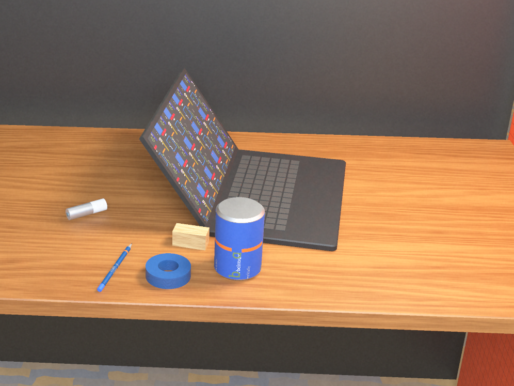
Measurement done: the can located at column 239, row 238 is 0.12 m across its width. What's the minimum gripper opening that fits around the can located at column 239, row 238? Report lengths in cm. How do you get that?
Real size: about 12.0 cm (given)
There's nothing to calculate: the width is 12.0 cm.
